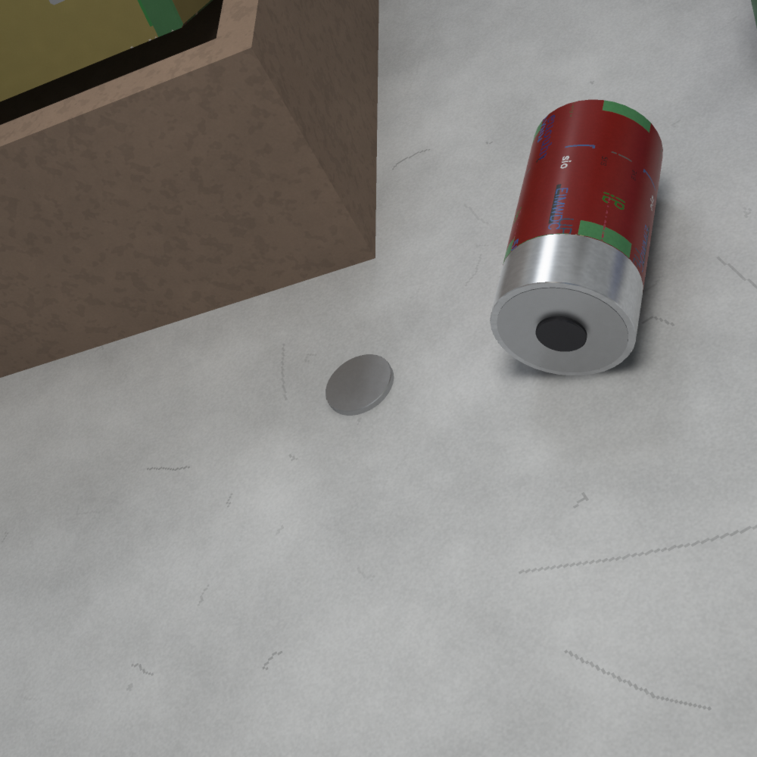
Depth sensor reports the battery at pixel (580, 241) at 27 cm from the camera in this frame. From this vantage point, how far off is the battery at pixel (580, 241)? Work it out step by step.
Depth = 27.0 cm (given)
No estimate is needed, so the answer is 27.0 cm.
